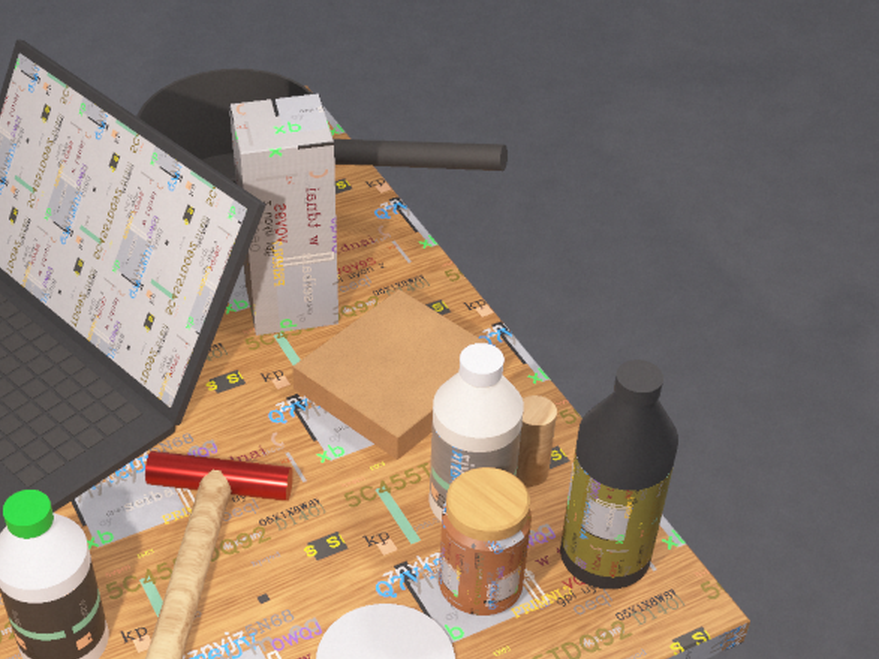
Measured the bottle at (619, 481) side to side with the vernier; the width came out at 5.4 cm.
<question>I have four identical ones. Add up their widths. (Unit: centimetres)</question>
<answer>That would be 21.6 cm.</answer>
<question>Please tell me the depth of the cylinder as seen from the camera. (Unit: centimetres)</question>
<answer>Depth: 88.3 cm.</answer>
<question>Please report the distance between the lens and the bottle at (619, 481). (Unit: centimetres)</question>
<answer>78.7 cm.</answer>
